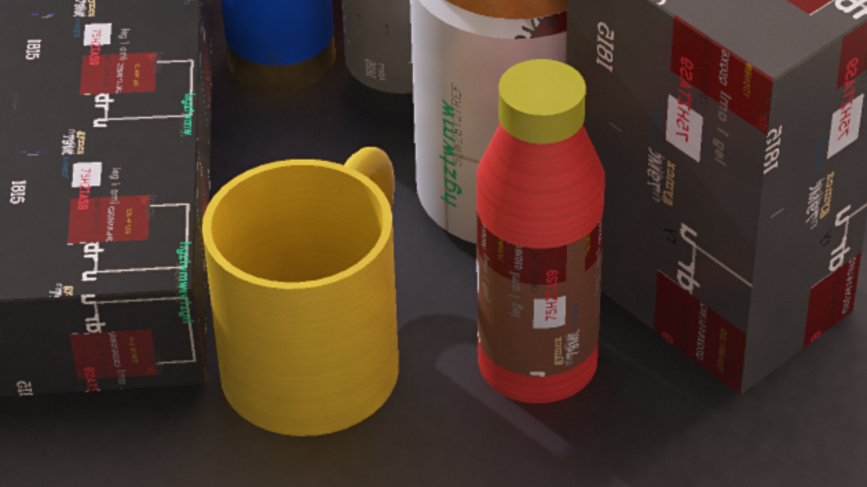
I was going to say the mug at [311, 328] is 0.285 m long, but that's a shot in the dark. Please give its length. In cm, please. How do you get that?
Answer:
Depth ≈ 85.8 cm
Edges: (293, 160), (325, 432)
Apparent span = √((325 - 293)² + (432 - 160)²) = 274 px
Focal length ≈ 2320 px
Real span = depth · apparent span / focal length = 85.8 · 274 / 2320 = 10.1 cm
